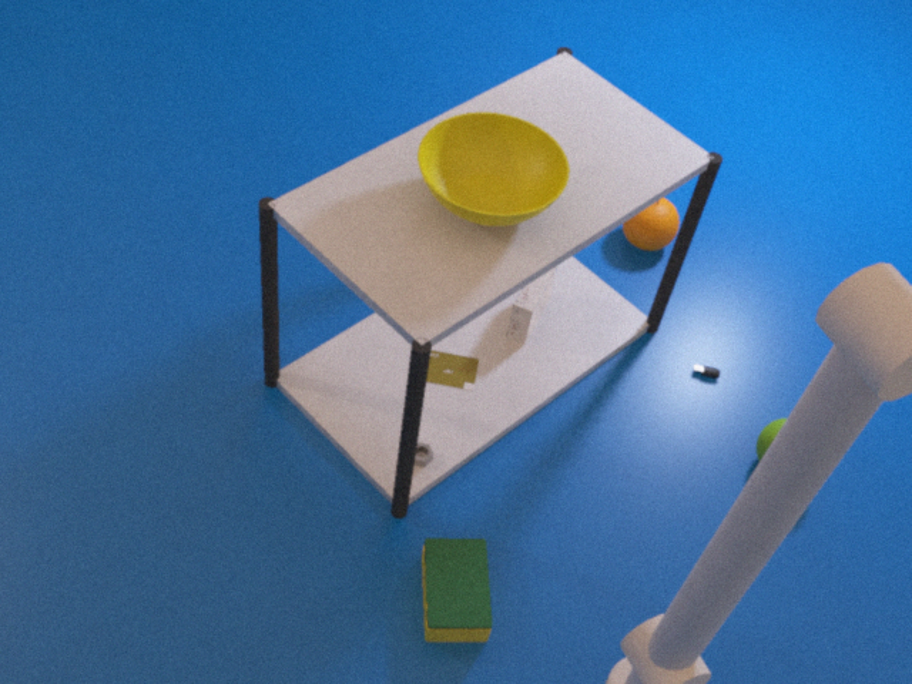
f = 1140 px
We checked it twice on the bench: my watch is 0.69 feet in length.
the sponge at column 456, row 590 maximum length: 0.4 feet
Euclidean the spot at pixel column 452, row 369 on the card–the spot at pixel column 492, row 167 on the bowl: 1 foot
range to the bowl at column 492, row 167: 4.3 feet
